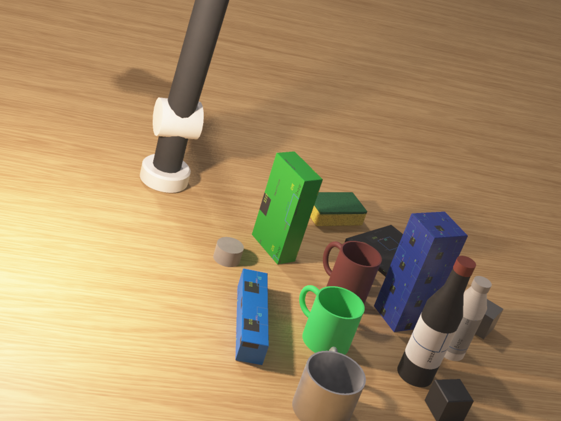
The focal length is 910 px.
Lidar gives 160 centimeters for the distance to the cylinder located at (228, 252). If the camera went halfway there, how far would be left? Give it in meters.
0.8
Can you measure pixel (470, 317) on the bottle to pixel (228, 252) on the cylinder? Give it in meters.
0.43
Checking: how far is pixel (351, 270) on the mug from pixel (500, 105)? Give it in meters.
1.24
